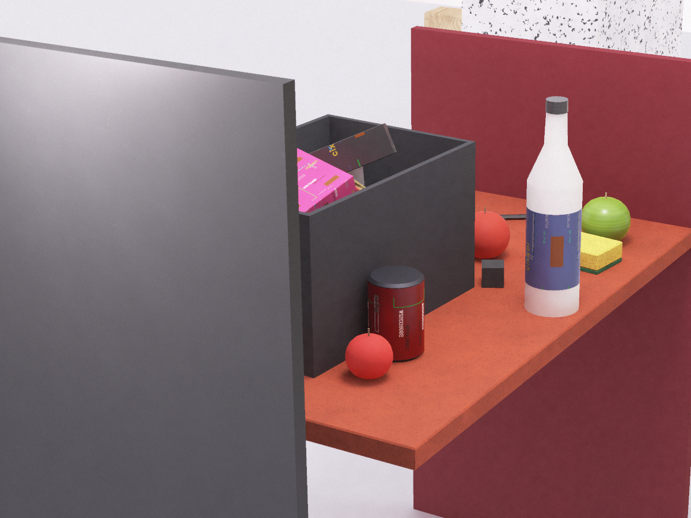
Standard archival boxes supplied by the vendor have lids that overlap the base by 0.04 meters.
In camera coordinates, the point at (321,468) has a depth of 3.29 meters.
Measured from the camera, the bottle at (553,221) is 2.26 meters away.
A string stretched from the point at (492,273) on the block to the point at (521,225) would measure 0.27 meters.
